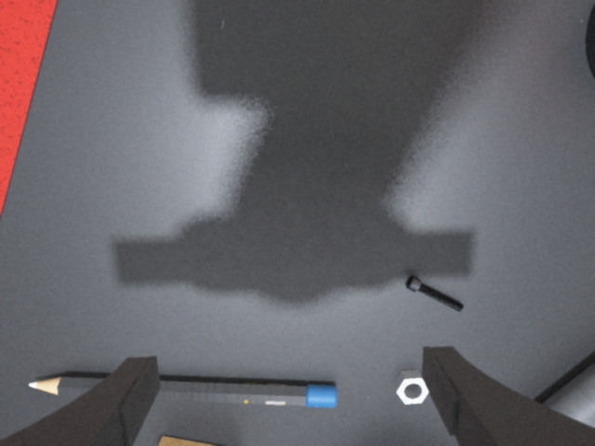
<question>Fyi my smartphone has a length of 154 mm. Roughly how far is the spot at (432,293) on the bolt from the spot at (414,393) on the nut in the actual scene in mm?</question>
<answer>52 mm</answer>
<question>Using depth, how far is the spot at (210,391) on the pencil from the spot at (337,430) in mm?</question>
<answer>66 mm</answer>
